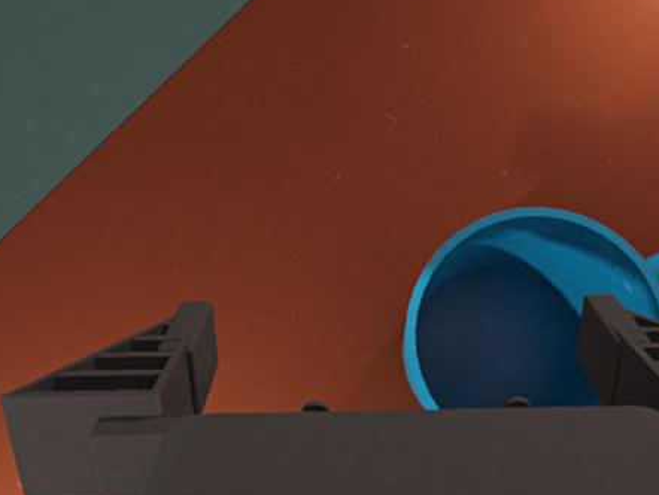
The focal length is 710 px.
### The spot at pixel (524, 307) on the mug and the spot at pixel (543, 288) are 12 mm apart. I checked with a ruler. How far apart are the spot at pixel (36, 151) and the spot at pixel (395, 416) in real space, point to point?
1152 mm

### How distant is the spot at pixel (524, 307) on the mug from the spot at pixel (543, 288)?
12 mm

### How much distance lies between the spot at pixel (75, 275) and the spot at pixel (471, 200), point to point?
183 mm

